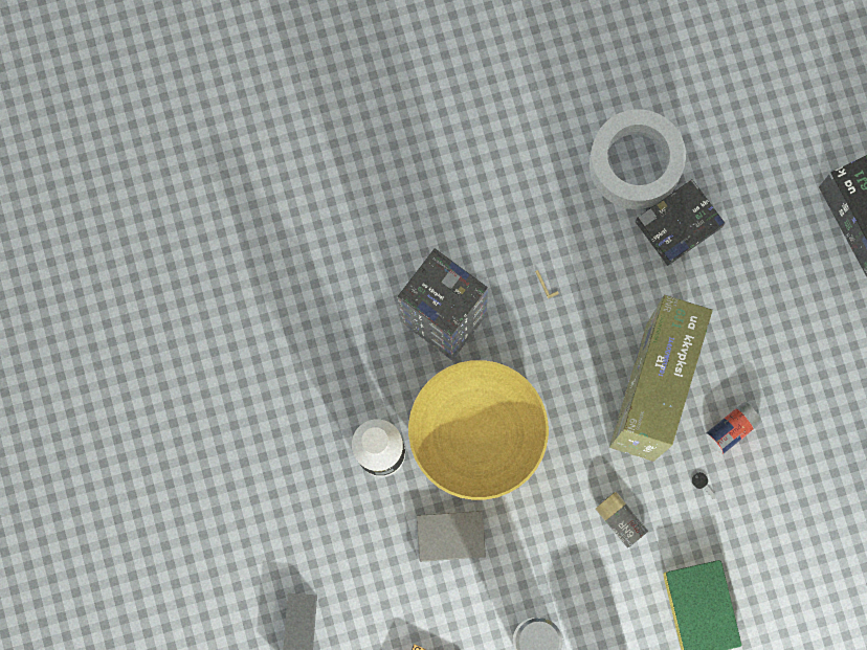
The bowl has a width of 16 cm.
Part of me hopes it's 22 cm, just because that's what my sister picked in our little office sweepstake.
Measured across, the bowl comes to 16 cm.
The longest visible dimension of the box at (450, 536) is 8 cm.
